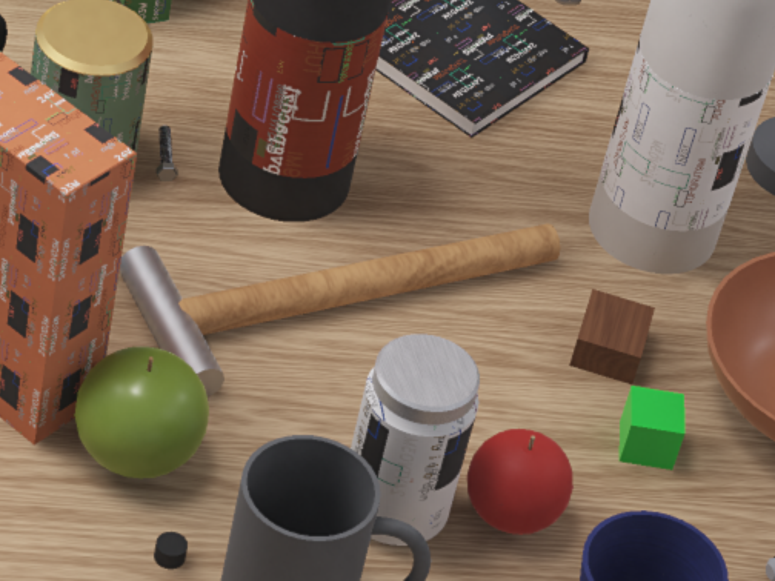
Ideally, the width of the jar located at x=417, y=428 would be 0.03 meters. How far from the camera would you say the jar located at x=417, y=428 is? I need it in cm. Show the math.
Actual span ≈ 6.4 cm
Endpoints: (359, 418), (466, 447)
Span in the image = √((466 − 359)² + (447 − 418)²) = 111 px
Focal length ≈ 3050 px
Distance from the camera = focal length × actual span ÷ span in the image = 3050 × 6.4 ÷ 111 = 175.9 cm
